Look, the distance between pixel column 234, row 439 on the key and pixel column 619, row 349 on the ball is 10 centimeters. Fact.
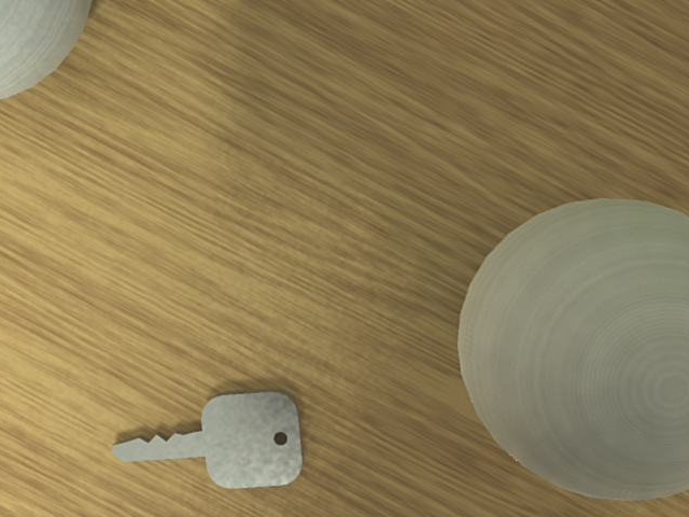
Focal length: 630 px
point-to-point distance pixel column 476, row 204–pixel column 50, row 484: 13 centimeters.
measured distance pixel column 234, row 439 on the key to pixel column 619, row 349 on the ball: 10 centimeters.
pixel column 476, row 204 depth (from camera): 16 centimeters.
